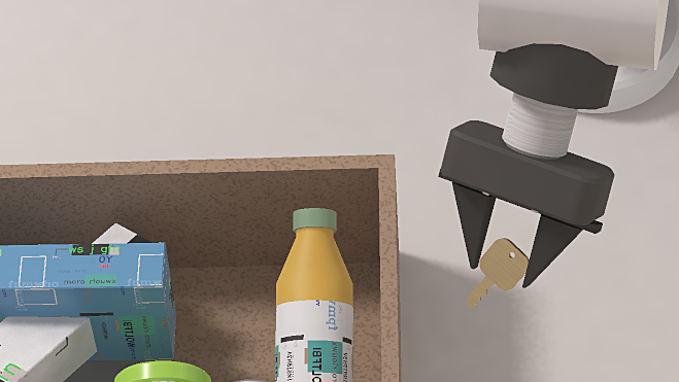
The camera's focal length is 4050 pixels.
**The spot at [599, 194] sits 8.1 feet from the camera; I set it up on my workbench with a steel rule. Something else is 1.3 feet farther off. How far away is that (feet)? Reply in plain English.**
That comes to 9.4 feet.

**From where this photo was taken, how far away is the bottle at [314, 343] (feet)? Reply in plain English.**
The bottle at [314, 343] has a depth from the camera of 9 feet.

